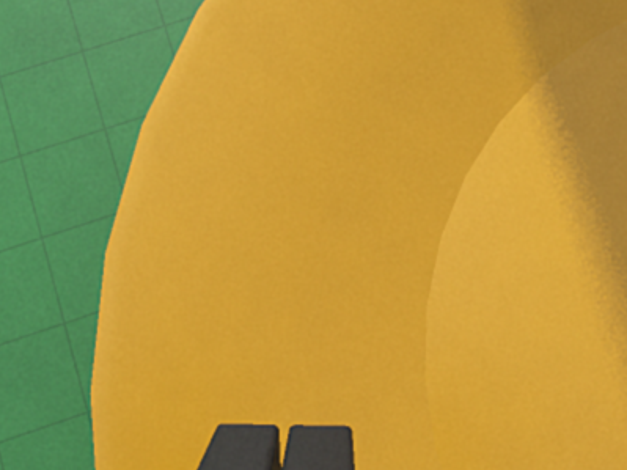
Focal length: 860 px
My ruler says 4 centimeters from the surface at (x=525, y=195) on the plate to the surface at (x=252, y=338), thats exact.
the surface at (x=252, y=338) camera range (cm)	10
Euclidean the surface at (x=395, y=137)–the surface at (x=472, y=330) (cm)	3
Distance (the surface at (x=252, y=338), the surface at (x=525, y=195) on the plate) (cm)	4
